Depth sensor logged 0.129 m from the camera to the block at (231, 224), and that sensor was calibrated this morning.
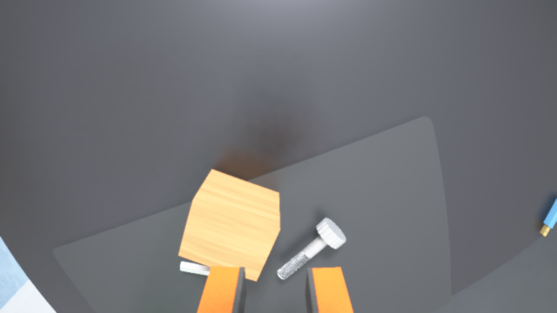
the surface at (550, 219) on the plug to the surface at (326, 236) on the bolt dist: 0.223 m.
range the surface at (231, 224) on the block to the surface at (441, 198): 0.139 m.
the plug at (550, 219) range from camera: 0.178 m.
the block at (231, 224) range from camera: 0.129 m.
